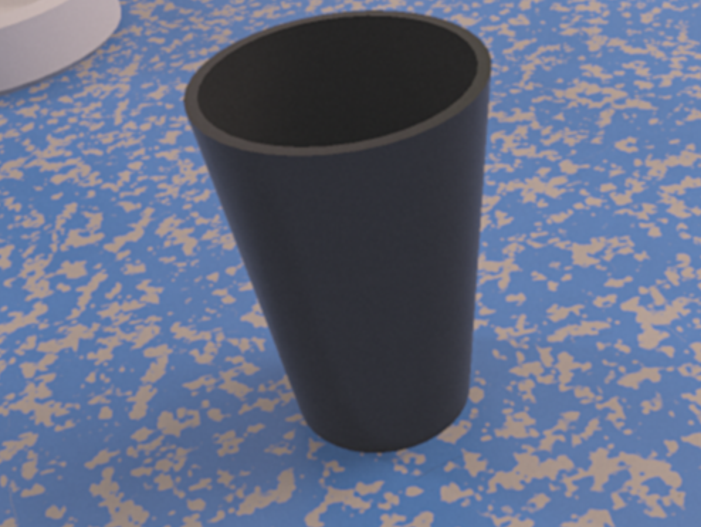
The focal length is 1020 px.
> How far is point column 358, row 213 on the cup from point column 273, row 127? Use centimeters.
6 centimeters
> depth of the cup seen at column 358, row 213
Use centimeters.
21 centimeters
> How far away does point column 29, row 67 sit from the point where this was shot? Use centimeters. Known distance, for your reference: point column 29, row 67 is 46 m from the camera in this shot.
46 m can't be right. It looks like about 46 centimeters.
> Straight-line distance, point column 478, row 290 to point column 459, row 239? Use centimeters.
9 centimeters
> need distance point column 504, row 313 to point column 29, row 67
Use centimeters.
27 centimeters
